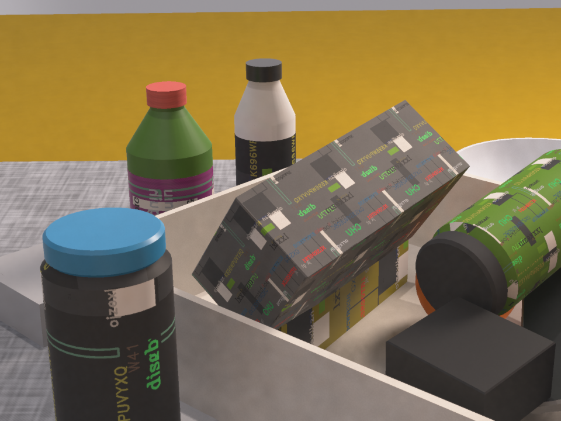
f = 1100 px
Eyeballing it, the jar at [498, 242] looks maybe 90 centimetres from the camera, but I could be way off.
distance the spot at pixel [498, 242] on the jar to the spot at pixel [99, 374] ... 24.6 centimetres.
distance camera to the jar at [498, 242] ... 65.2 centimetres.
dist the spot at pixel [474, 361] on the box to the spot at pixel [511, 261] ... 7.8 centimetres.
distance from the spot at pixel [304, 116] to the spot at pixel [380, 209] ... 285.4 centimetres.
